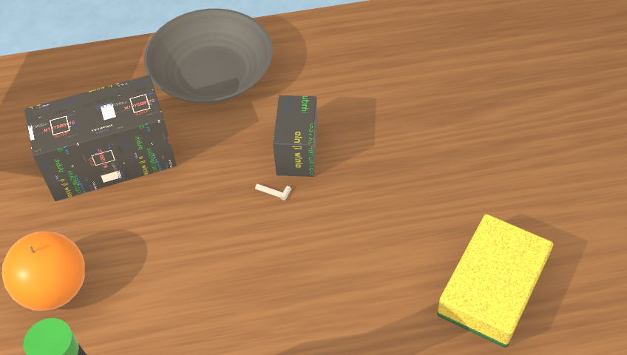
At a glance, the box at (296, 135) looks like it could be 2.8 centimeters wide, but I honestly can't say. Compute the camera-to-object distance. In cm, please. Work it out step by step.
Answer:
Physical size ~ 4.2 cm
Edges: (274, 135), (317, 136)
Size in pixels = sqrt((317 - 274)**2 + (136 - 135)**2) = 43 px
Focal length ~ 840 px
Depth = focal length * physical size / size in pixels = 840 * 4.2 / 43 = 82.0 cm
